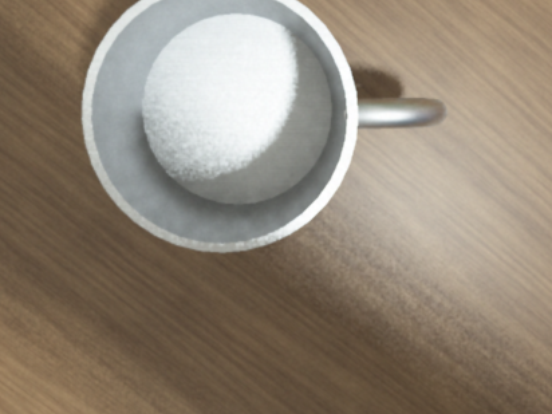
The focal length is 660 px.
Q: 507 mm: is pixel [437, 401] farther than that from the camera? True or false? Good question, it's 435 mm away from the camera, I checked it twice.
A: false
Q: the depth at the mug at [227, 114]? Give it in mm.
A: roughly 399 mm
